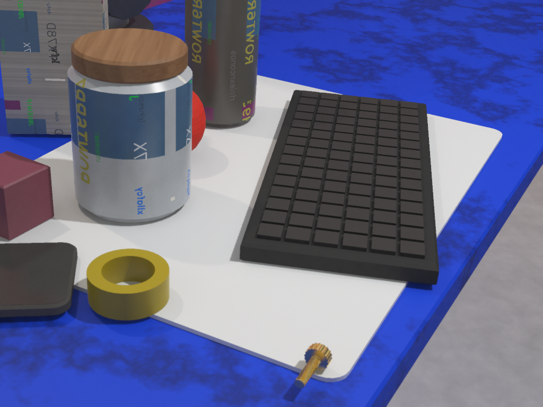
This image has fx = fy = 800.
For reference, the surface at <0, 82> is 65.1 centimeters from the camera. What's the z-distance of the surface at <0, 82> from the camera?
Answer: 65.1 centimeters from the camera.
